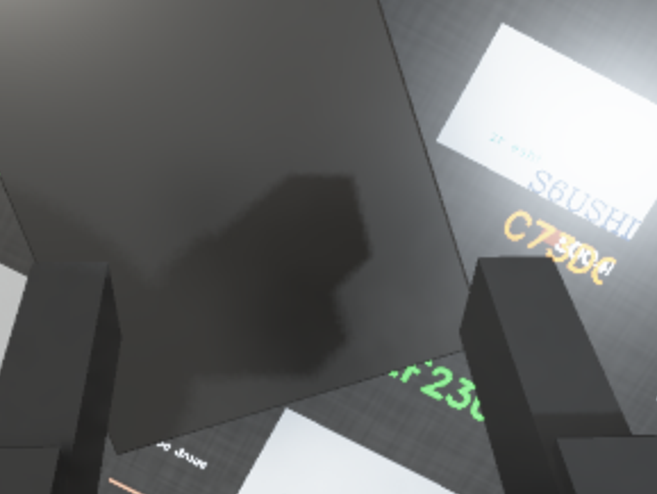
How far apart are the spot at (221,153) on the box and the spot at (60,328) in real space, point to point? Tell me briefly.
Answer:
Just about 0.084 metres.
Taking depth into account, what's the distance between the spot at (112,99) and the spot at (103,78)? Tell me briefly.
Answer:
Just about 0.006 metres.
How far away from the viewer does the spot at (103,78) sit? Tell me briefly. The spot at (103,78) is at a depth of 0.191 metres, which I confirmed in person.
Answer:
It's 0.191 metres away.
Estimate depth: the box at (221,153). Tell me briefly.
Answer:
It's 0.196 metres away.
